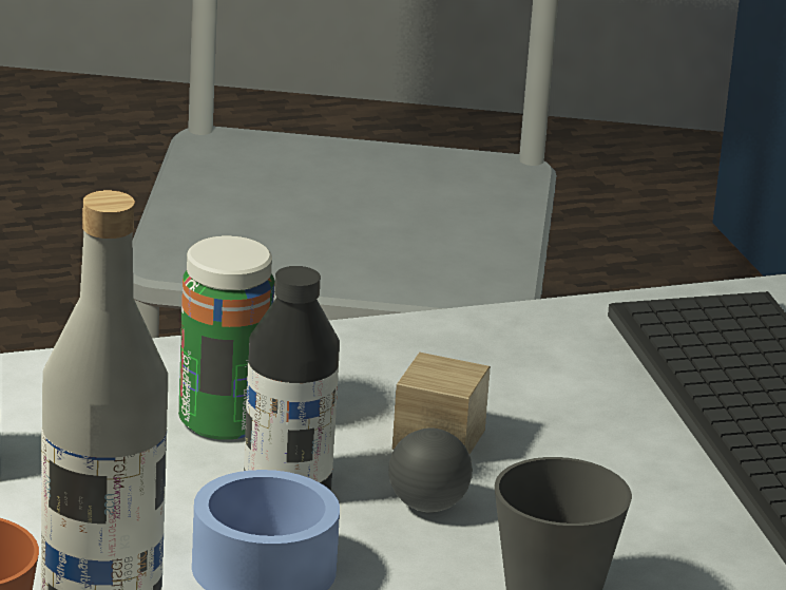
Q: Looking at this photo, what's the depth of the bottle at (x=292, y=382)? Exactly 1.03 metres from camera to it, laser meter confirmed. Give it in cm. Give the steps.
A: Distance from the camera = 103.0 cm (as stated)
So the depth is 103.0 cm.
